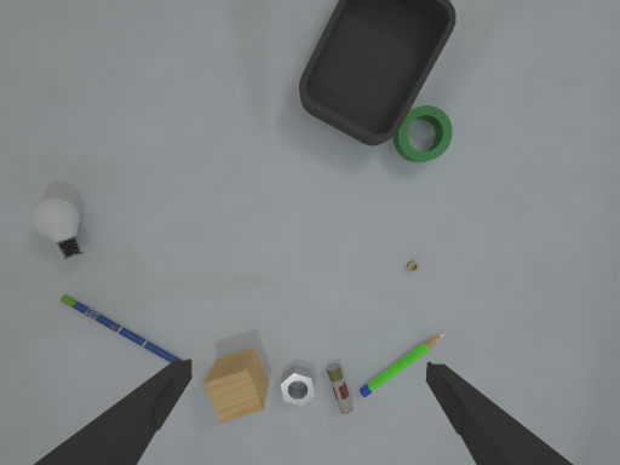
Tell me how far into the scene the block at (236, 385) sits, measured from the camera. 31 cm
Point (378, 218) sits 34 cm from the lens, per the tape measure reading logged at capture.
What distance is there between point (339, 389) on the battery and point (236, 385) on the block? 11 cm
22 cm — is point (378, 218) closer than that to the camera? No
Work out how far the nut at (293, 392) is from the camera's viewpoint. 36 cm
